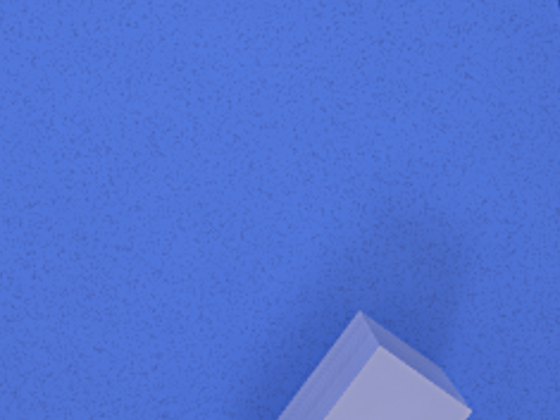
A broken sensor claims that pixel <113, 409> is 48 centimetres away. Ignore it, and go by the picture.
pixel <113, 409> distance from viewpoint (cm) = 38
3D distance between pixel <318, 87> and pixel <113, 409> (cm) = 16
